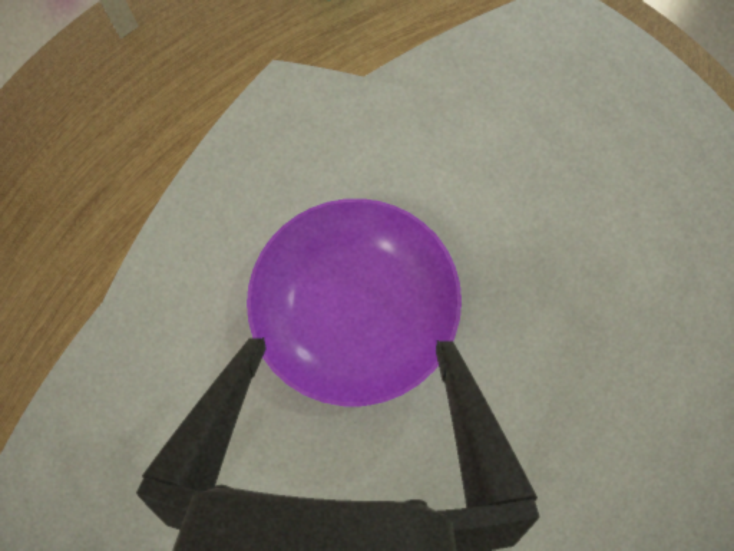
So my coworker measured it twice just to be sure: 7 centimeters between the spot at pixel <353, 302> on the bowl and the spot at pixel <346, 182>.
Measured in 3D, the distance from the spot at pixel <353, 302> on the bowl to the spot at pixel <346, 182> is 7 centimeters.
